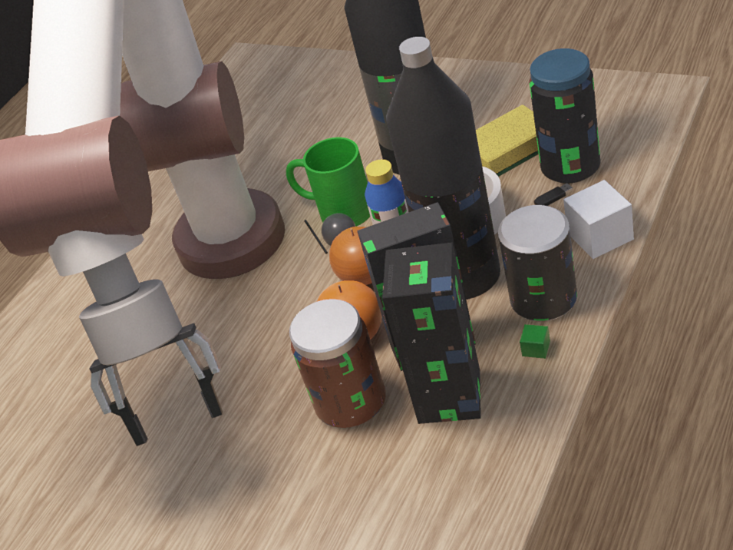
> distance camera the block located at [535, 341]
115 cm
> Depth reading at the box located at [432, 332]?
104 cm
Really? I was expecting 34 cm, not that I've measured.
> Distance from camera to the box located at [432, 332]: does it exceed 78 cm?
yep
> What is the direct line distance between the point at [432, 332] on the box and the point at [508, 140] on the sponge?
43 cm
